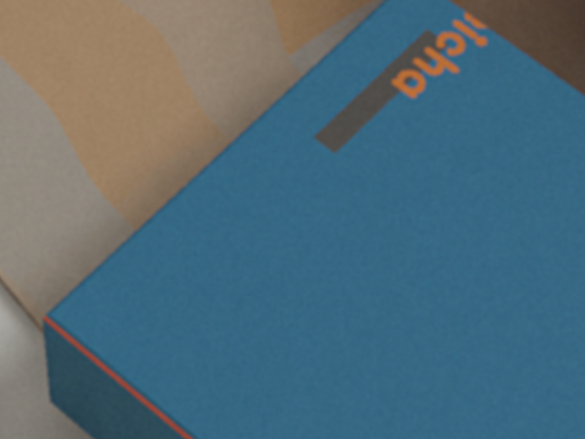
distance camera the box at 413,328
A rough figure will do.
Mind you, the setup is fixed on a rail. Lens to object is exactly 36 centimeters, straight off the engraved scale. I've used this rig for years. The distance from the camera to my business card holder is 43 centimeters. 36 centimeters
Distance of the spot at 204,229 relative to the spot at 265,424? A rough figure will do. 4 centimeters
